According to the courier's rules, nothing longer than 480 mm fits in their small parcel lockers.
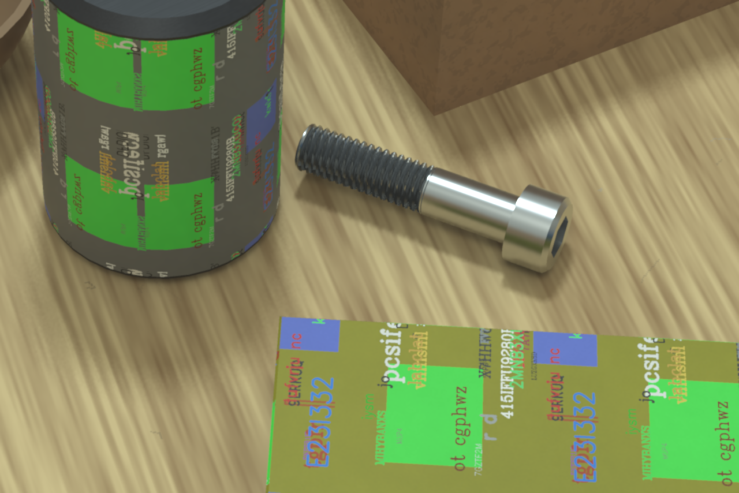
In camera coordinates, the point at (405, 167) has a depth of 888 mm.
